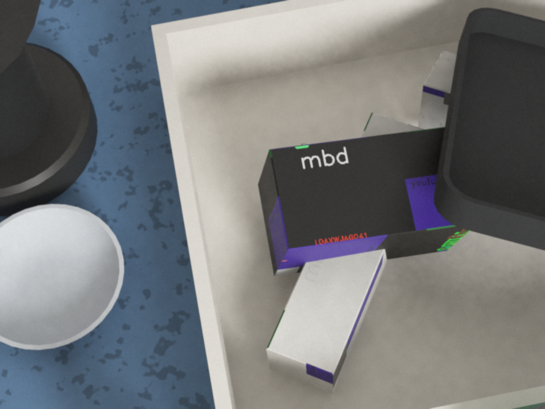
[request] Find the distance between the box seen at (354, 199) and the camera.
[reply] 602mm
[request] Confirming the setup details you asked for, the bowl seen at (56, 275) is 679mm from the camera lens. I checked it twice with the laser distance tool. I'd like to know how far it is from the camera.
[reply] 679mm
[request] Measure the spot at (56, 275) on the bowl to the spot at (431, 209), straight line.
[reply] 255mm
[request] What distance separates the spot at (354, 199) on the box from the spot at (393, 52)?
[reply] 187mm
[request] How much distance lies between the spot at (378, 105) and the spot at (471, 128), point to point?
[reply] 121mm
